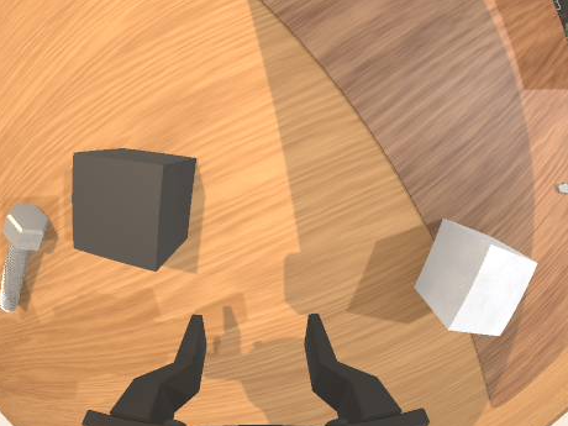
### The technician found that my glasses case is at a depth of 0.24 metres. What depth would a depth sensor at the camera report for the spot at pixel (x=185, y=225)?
0.121 metres, roughly.

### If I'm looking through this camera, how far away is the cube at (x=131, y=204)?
That's 0.085 metres.

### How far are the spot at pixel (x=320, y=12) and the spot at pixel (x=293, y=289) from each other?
Roughly 0.13 metres.

